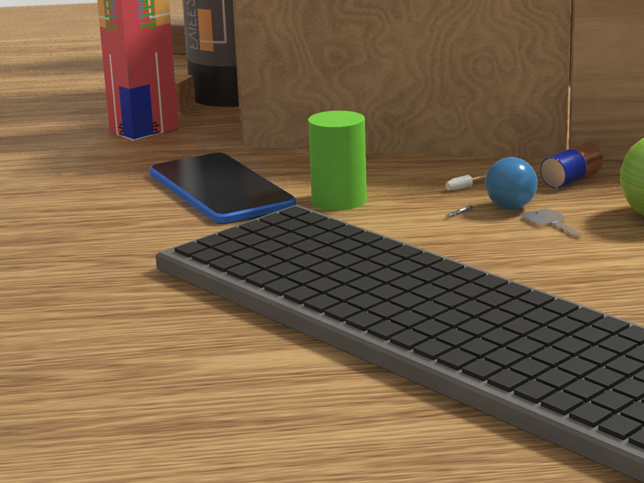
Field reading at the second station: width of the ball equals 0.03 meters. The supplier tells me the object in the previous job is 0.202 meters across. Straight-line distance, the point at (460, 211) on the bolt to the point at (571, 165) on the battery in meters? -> Straight line: 0.083 meters.
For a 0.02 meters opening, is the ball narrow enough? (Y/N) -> N
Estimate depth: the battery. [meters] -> The depth is 0.853 meters.
